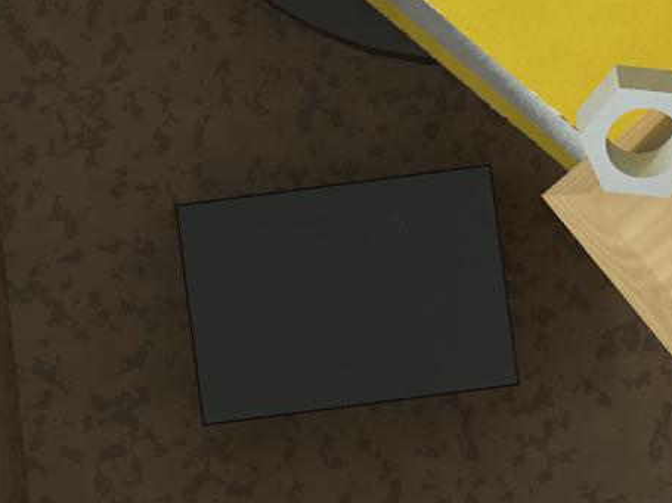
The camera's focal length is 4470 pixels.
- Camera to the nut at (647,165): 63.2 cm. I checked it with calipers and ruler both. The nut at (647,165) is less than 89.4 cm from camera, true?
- yes
